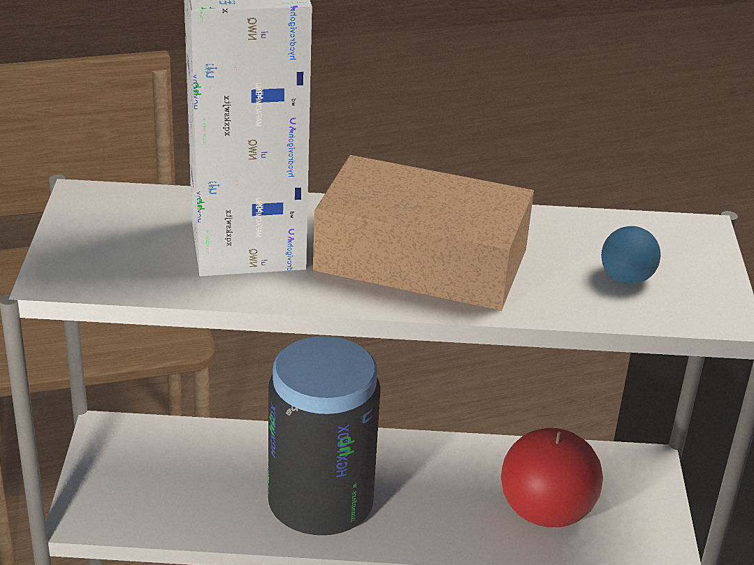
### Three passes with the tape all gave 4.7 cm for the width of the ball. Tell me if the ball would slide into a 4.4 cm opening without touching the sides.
no

